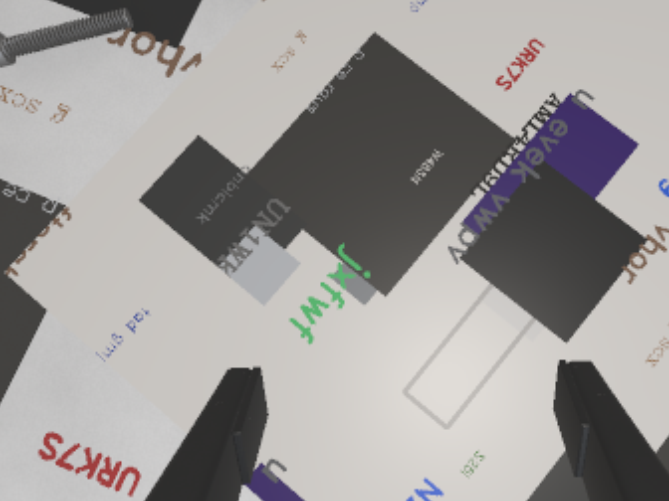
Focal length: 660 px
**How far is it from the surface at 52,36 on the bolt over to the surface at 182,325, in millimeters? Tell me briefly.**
Around 94 millimetres.

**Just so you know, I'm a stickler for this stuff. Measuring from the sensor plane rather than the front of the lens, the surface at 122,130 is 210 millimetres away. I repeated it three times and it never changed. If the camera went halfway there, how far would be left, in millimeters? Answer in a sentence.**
That would be 105 millimetres.

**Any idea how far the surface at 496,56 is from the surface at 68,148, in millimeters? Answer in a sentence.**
It comes to 133 millimetres.

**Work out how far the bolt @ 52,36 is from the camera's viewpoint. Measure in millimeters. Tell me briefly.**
Depth: 211 millimetres.

